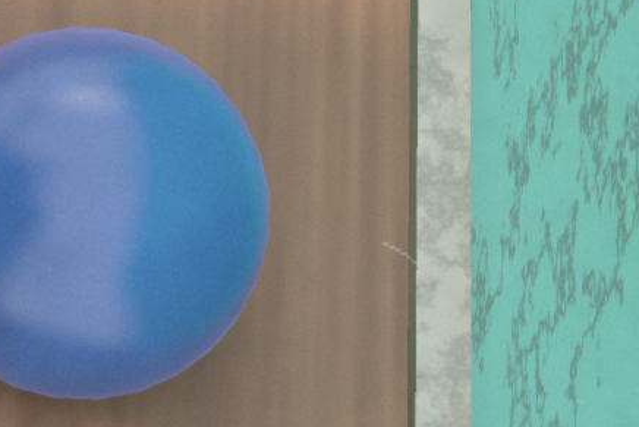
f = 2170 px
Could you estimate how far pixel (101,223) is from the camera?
35.6 centimetres.
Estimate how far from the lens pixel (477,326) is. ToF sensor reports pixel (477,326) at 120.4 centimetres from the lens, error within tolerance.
120.4 centimetres.
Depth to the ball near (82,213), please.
35.5 centimetres.
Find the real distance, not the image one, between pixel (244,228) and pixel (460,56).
90.3 centimetres.
